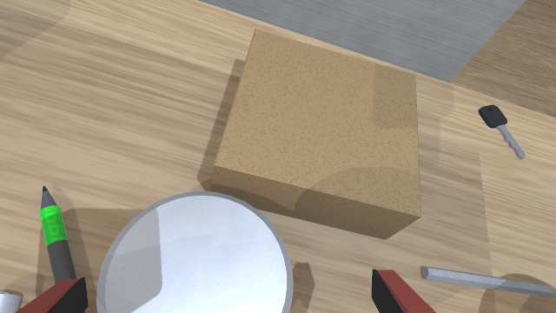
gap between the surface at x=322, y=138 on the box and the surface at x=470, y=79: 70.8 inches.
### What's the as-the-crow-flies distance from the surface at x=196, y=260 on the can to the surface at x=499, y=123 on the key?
10.3 inches

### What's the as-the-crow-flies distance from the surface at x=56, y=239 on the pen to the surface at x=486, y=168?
11.1 inches

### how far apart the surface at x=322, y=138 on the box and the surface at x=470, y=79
70.8 inches

